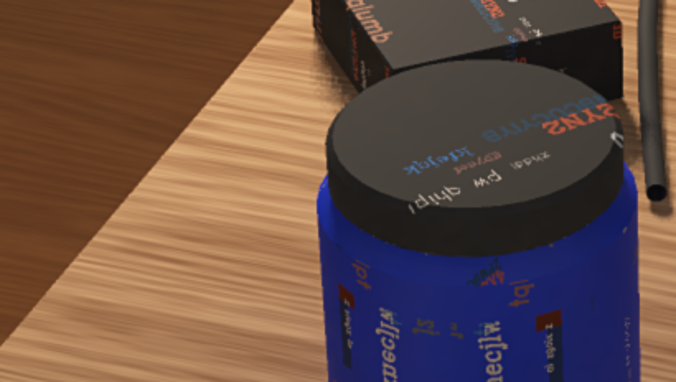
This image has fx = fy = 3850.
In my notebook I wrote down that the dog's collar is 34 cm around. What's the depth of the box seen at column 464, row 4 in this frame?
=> 119.2 cm
